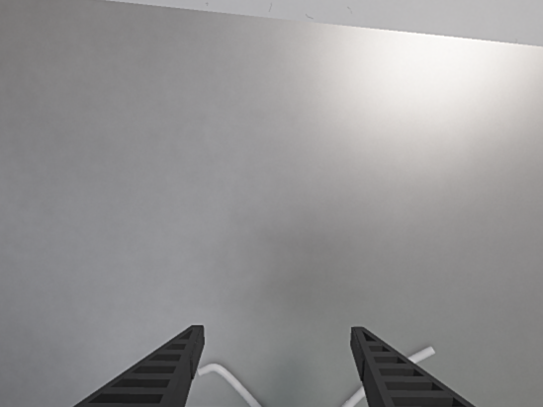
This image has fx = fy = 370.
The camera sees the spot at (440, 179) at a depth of 9.4 in.
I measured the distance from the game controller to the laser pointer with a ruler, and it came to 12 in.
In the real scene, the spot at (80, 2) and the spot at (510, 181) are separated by 12.1 in, point to point.
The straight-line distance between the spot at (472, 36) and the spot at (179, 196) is 8.5 in.
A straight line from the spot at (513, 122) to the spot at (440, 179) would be 2.3 in long.
